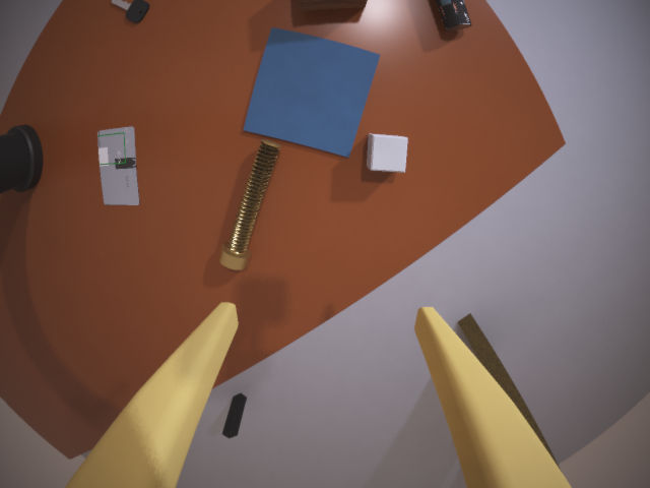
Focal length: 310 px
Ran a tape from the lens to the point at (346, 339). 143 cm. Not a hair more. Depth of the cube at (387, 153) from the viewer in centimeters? 24.6 cm
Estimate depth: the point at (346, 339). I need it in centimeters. 143 cm
